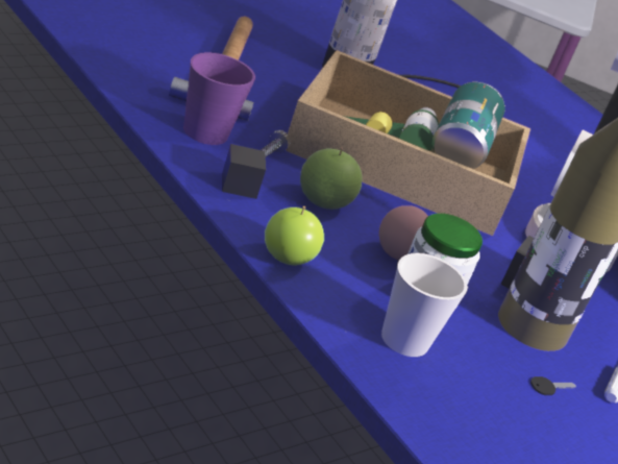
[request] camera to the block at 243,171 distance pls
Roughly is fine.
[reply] 134cm
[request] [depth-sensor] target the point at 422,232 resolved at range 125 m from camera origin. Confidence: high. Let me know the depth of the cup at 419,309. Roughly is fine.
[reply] 115cm
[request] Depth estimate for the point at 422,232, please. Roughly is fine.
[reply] About 125cm, going by the photo. Is 125 m a typo?
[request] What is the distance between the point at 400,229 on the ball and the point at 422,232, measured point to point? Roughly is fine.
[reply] 6cm
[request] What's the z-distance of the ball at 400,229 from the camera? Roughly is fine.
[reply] 131cm
